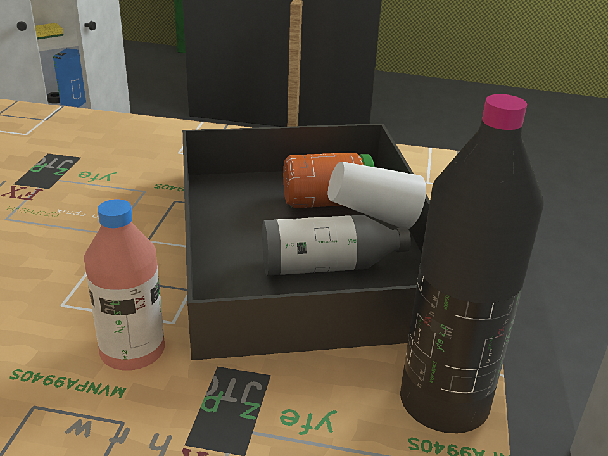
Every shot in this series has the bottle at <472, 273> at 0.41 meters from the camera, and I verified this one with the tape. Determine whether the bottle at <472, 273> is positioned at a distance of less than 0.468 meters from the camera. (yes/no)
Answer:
yes
